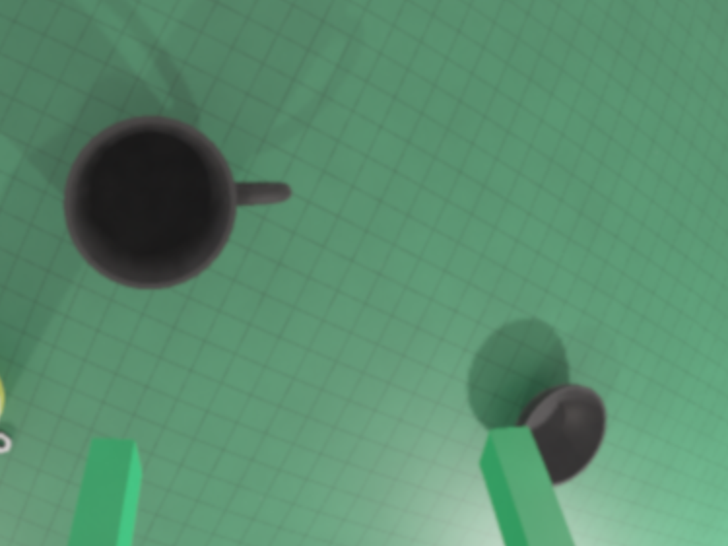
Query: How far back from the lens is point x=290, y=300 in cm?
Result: 43.1 centimetres
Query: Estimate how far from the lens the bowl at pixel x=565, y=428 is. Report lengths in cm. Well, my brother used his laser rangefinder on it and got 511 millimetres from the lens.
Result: 51.1 centimetres
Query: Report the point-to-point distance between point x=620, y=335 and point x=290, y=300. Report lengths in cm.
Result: 28.7 centimetres
